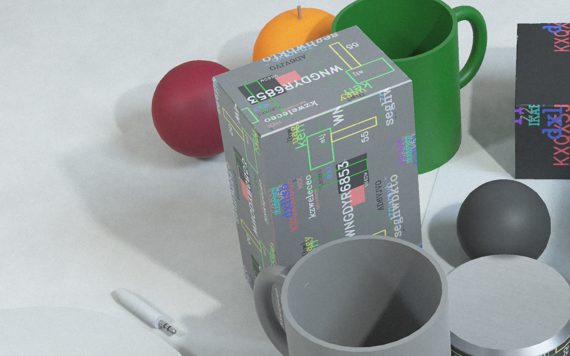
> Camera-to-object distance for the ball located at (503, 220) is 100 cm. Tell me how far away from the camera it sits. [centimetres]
100
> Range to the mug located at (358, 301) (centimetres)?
94.1
